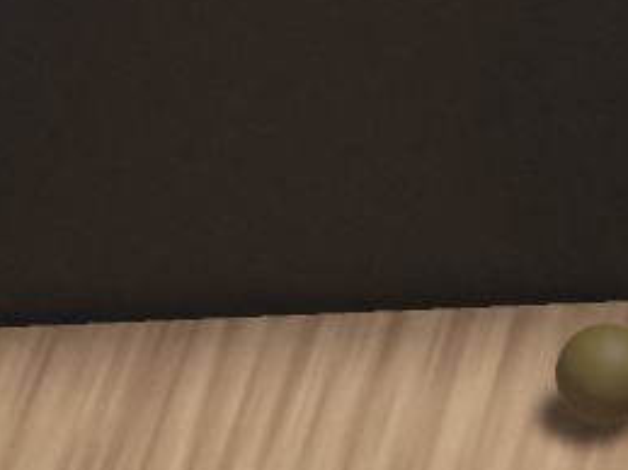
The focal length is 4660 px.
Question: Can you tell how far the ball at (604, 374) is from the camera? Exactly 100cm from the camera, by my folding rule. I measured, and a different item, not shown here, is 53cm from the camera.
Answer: 100cm

